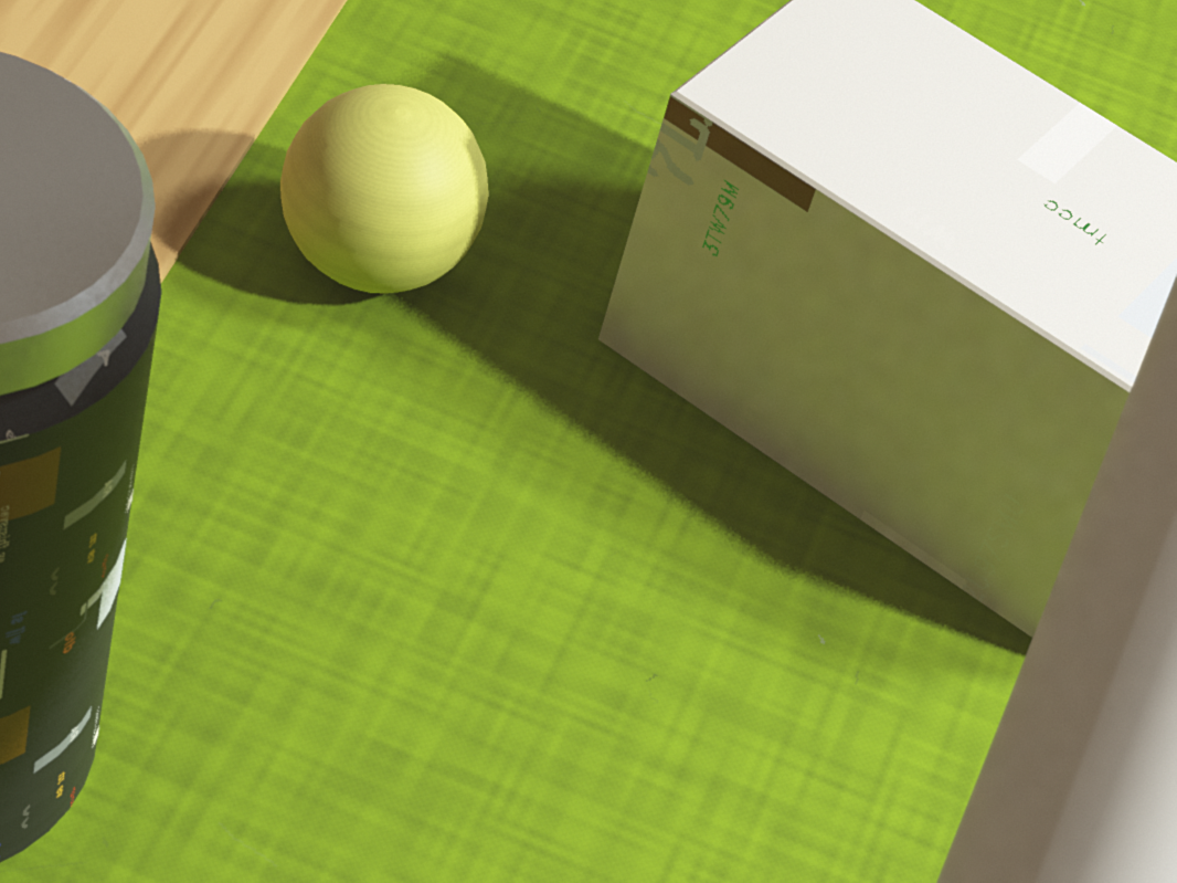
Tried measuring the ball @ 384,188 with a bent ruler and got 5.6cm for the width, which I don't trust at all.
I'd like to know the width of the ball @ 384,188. About 4.2cm
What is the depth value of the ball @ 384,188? About 63.6cm
